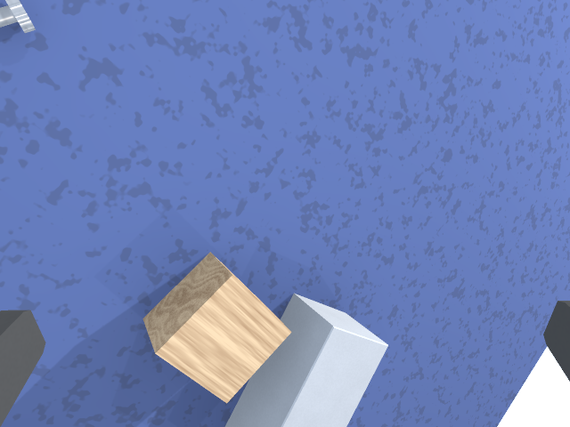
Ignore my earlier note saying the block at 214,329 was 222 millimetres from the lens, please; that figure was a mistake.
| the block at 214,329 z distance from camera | 129 millimetres |
